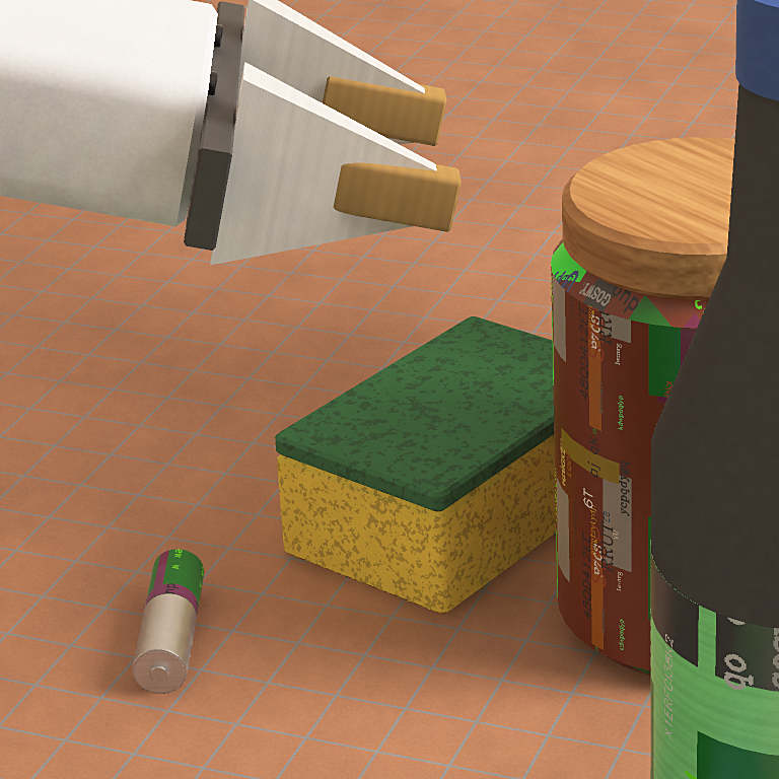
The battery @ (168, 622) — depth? 65.5cm
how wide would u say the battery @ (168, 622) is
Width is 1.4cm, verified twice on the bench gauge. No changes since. 1.4cm
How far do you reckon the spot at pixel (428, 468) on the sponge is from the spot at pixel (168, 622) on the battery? 8.3cm
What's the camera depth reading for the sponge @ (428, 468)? 68.8cm
